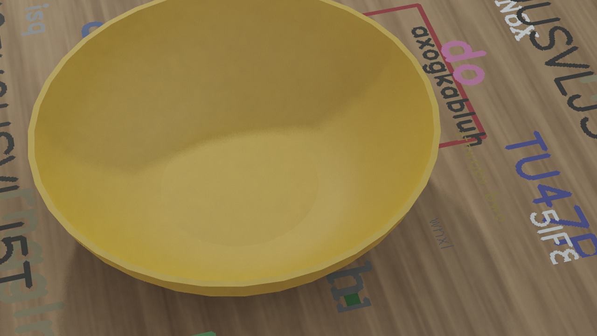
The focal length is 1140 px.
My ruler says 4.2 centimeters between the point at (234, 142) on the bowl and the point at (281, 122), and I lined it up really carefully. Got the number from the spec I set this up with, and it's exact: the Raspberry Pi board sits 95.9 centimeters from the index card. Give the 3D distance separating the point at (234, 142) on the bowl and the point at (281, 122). 4.2 centimeters
